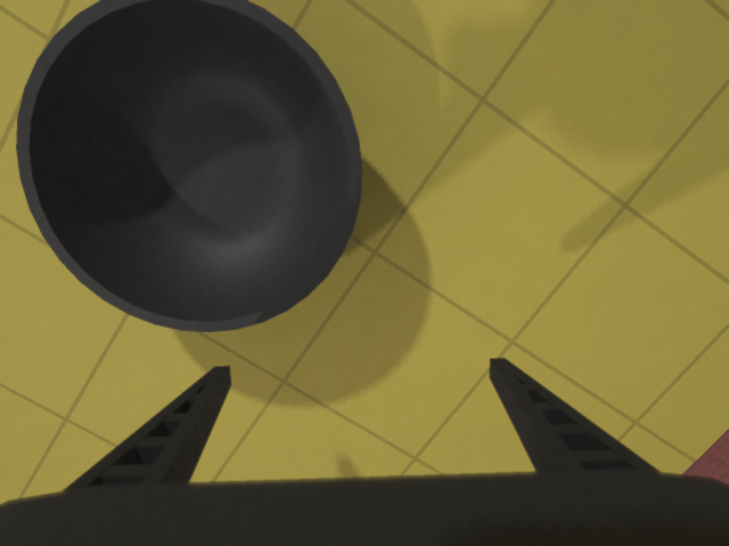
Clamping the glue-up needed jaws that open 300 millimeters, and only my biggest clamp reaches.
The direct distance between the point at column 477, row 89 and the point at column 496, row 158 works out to 20 millimeters.
